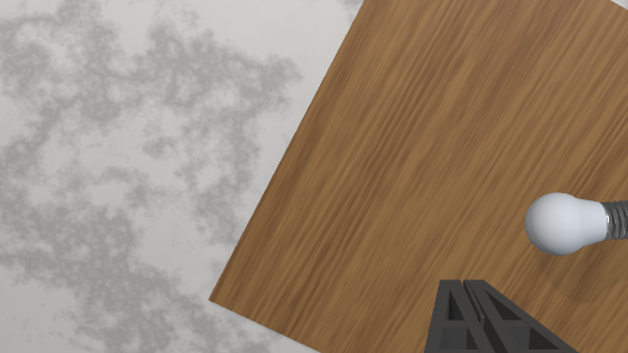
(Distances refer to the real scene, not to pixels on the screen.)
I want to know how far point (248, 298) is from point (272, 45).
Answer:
about 0.179 metres
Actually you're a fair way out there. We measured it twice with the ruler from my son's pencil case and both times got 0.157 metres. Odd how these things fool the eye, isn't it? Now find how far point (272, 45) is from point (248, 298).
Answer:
0.157 metres
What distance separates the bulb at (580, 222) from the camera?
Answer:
about 0.358 metres
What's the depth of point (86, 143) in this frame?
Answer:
about 0.386 metres
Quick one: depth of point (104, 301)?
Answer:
about 0.412 metres
